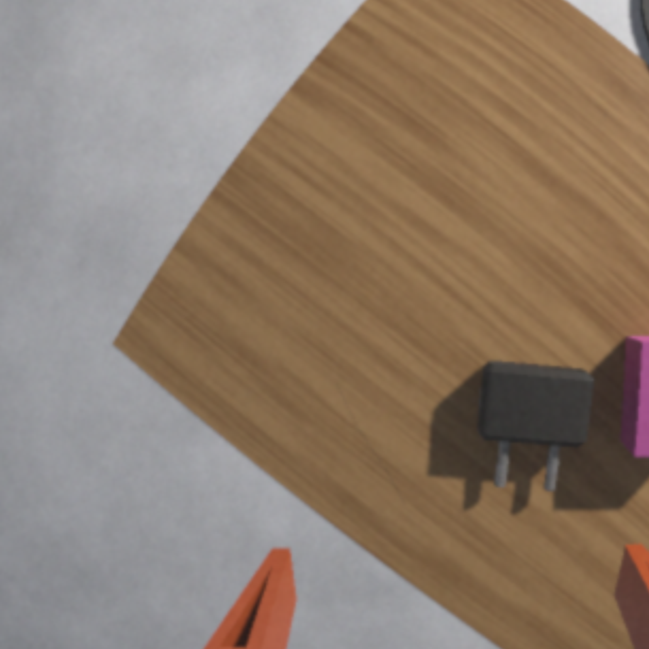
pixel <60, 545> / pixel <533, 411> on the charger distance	22.6 centimetres
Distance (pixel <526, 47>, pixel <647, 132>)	5.6 centimetres
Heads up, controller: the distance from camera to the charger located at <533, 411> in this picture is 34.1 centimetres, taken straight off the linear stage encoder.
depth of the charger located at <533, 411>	34.1 centimetres
